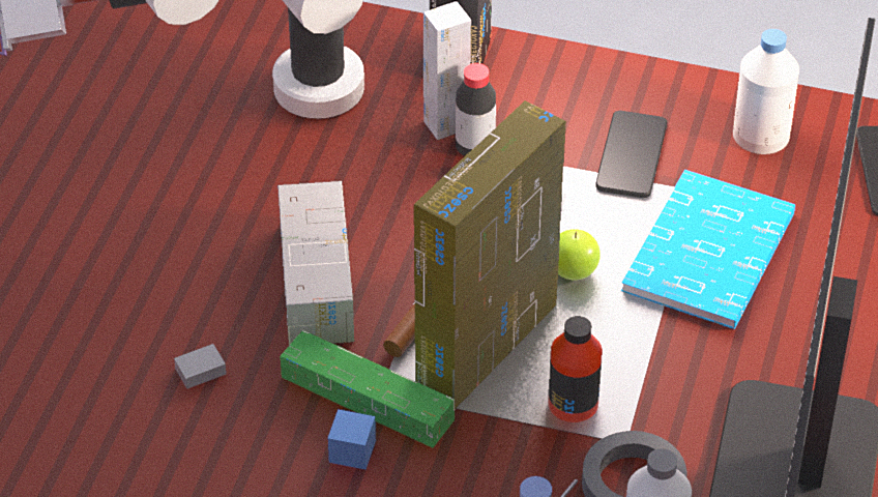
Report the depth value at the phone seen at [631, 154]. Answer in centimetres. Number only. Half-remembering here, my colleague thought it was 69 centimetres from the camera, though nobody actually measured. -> 299
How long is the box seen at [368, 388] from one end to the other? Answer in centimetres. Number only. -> 20
